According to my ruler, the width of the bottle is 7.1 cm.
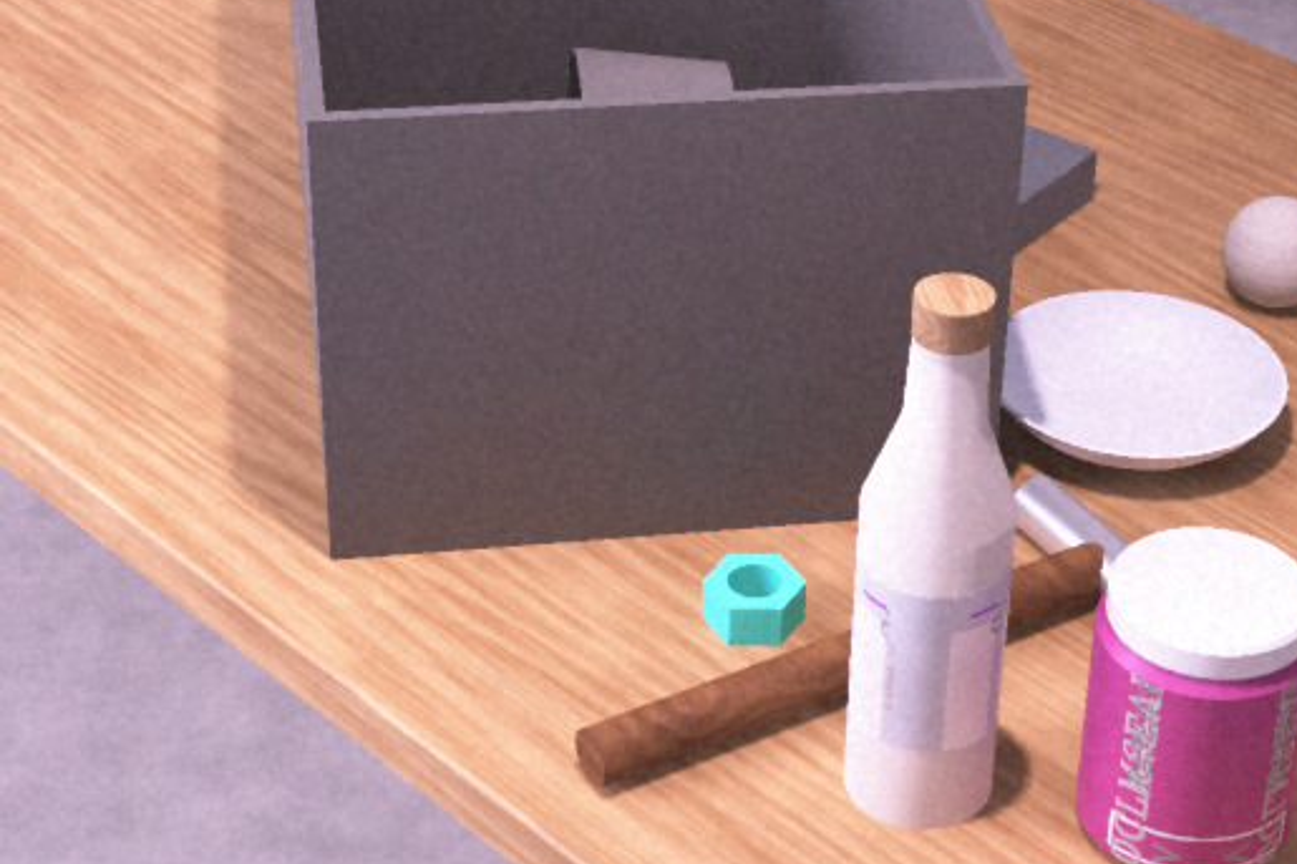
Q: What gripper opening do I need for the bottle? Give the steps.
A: True size ≈ 7.1 cm (from the question)
Answer: 7.1 cm
